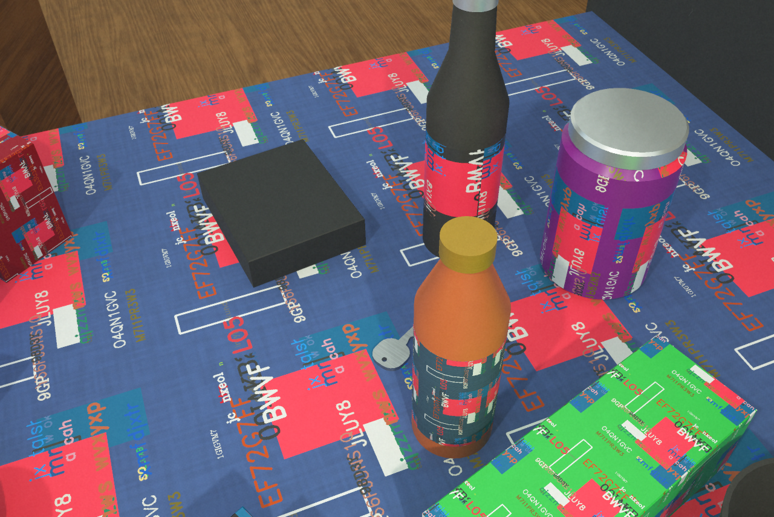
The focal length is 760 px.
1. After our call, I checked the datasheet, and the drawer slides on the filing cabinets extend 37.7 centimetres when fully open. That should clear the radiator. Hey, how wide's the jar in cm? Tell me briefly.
That'd be about 8.3 centimetres.
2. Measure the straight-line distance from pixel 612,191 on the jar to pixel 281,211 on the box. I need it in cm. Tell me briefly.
Just about 26.6 centimetres.
